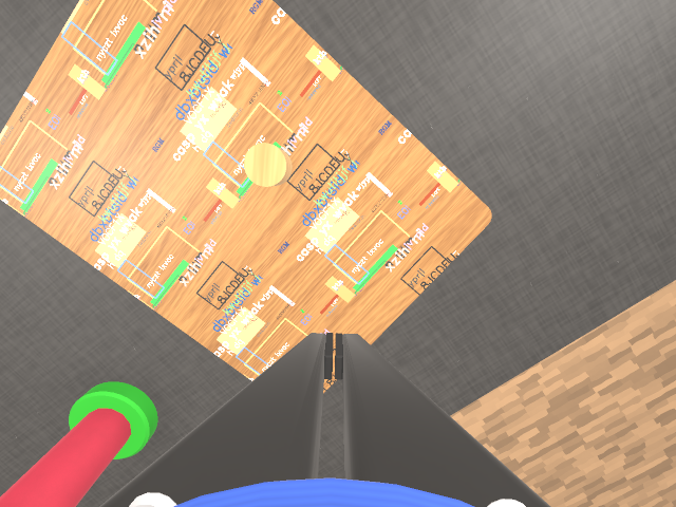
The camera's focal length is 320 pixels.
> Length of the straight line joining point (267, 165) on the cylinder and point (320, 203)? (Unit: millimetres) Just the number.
68
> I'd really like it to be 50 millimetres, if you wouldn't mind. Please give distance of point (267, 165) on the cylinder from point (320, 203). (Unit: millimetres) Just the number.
68
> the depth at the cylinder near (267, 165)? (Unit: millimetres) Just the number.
277
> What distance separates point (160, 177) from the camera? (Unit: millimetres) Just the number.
317
